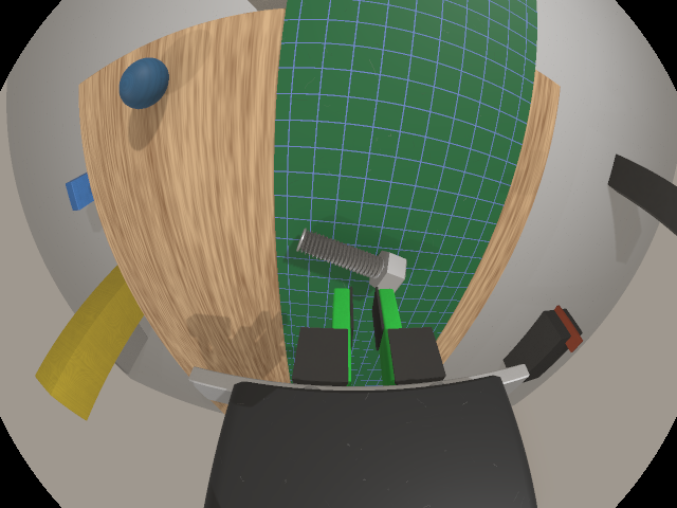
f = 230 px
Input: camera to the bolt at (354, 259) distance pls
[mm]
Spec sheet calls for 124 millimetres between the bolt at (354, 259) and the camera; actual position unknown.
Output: About 181 millimetres
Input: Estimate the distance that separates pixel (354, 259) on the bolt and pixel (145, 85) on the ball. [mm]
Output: About 210 millimetres
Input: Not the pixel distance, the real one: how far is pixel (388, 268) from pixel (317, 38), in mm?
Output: About 178 millimetres
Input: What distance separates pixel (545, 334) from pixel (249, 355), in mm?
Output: About 2498 millimetres
